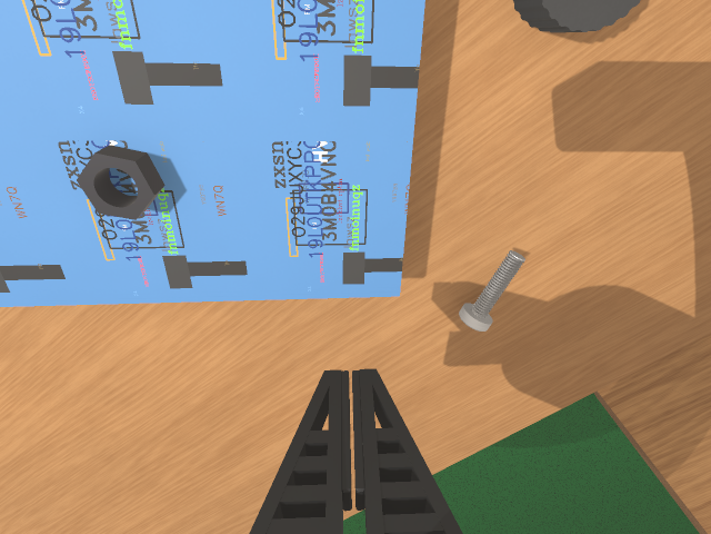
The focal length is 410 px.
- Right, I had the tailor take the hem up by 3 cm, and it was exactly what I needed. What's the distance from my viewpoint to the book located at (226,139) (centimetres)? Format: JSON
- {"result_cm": 13}
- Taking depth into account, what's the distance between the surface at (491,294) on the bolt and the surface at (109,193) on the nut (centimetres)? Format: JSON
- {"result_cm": 15}
